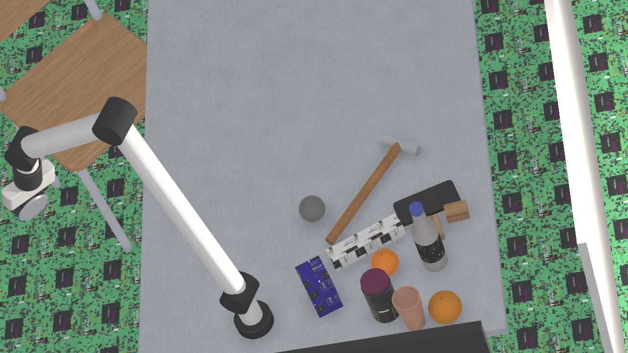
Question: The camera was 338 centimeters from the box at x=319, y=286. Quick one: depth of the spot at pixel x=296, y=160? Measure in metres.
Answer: 3.67 m.

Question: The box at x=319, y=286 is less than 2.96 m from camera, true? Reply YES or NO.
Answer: NO.

